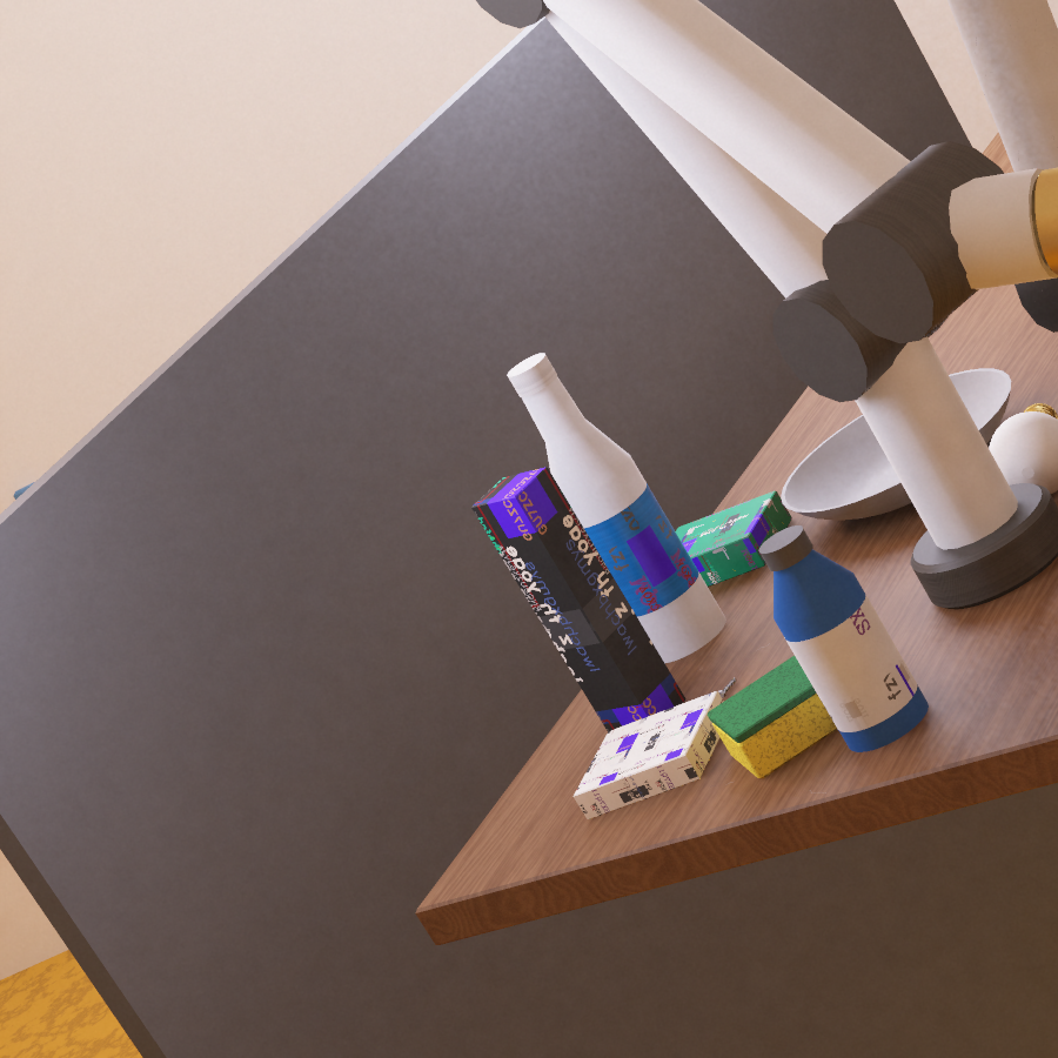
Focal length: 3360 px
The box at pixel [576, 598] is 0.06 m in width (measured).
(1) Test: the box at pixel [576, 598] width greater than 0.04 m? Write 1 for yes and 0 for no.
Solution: 1
